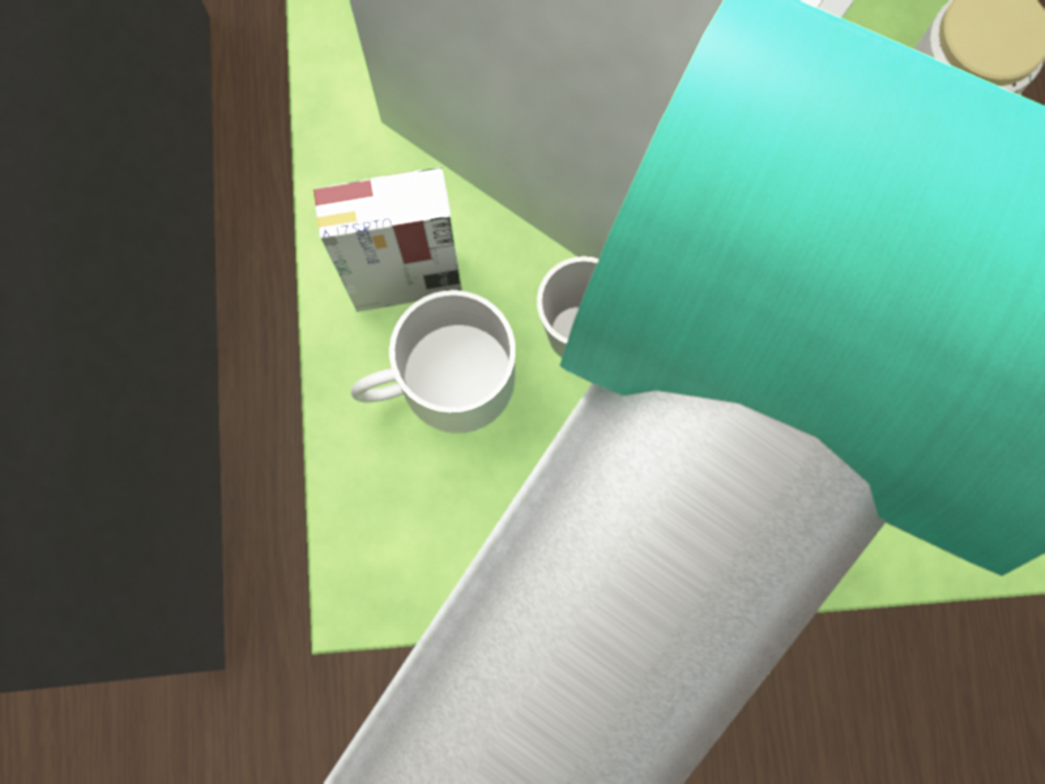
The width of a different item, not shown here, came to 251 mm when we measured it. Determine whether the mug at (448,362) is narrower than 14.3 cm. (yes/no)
yes

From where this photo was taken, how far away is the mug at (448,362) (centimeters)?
It's about 90.3 cm away.

